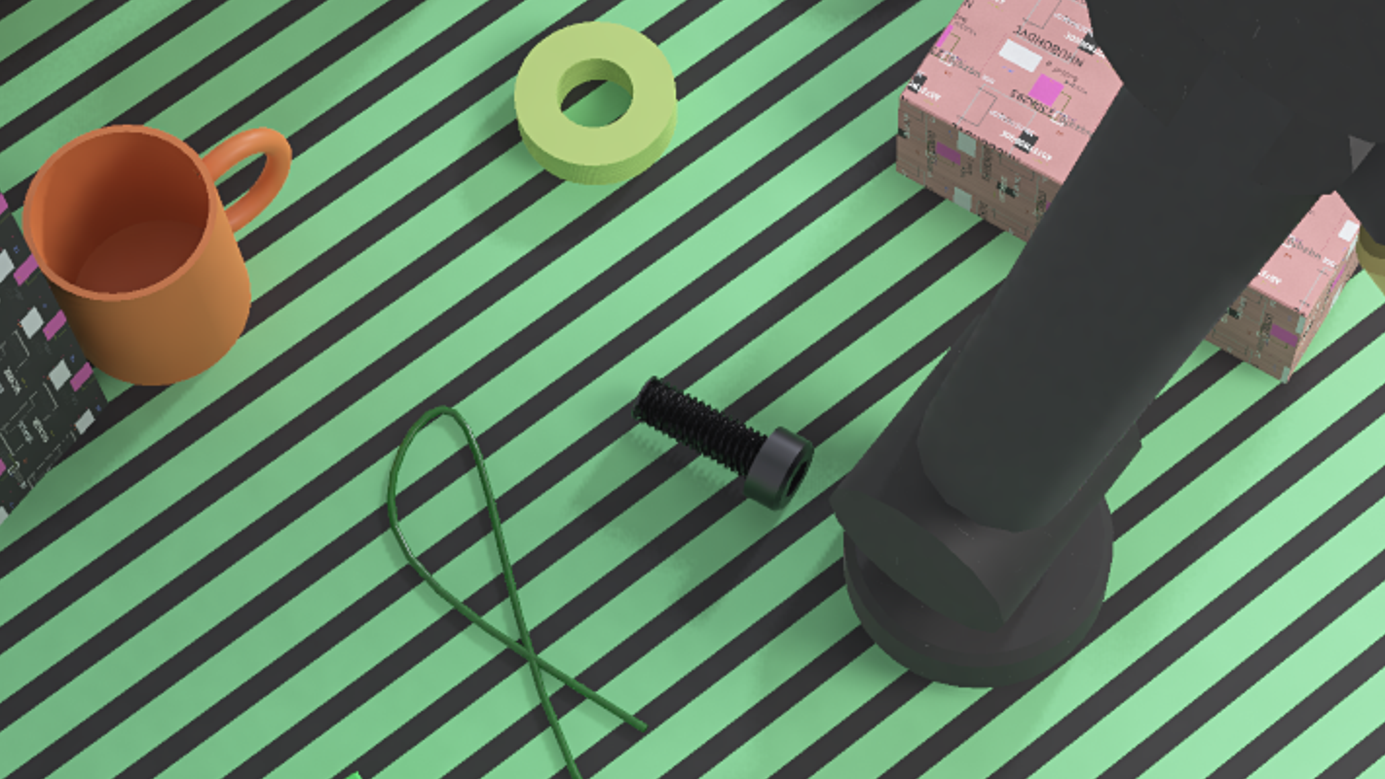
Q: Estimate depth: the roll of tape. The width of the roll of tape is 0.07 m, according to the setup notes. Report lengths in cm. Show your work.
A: Real size = 7.0 cm, as given
Edge pixels: (515, 103), (674, 103)
Apparent size = 674 − 515 = 159 px
Focal length ≈ 3500 px
Distance from the camera = focal length × real size ÷ apparent size = 3500 × 7.0 ÷ 159 = 154.1 cm
